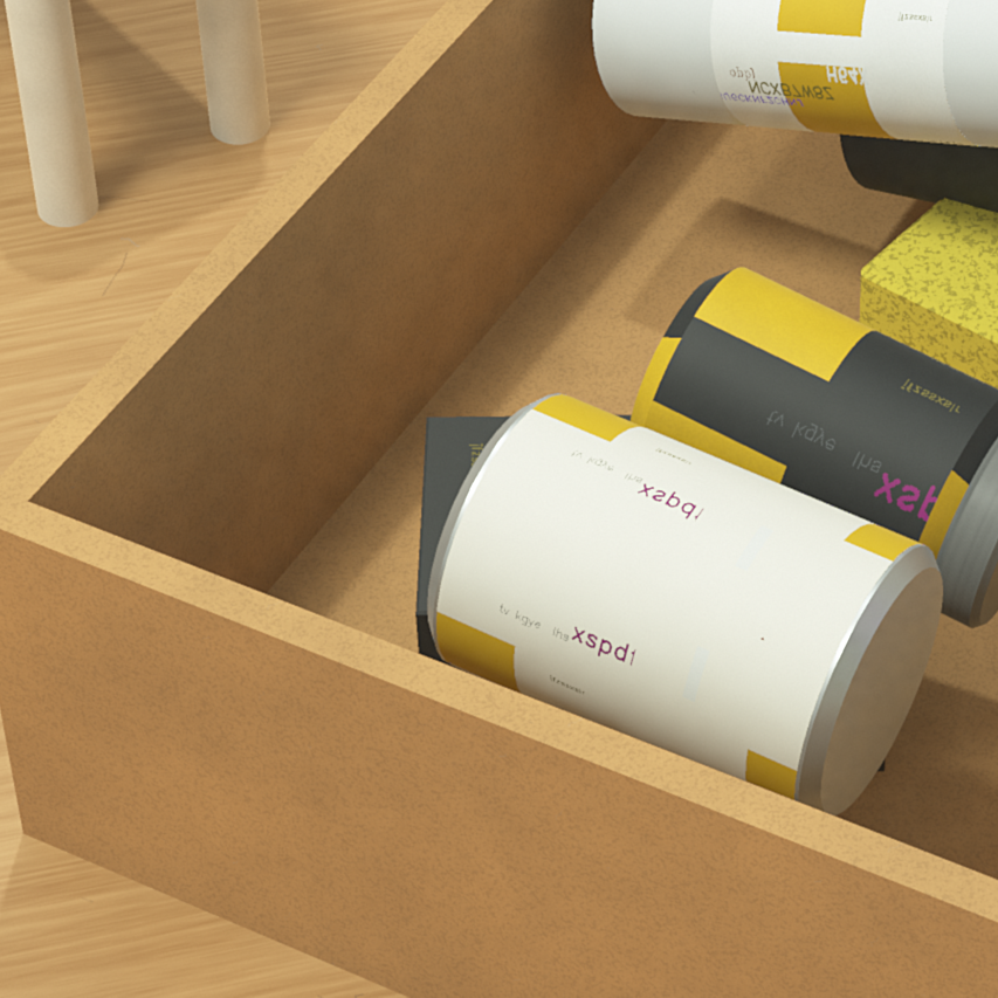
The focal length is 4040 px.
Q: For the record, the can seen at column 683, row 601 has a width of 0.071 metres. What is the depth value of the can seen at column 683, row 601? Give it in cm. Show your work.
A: Physical size = 7.1 cm (given)
Endpoints: (627, 735), (739, 468)
Apparent size = √((739 − 627)² + (735 − 468)²) = 290 px
Depth = focal length × physical size / apparent size = 4040 × 7.1 / 290 = 98.9 cm
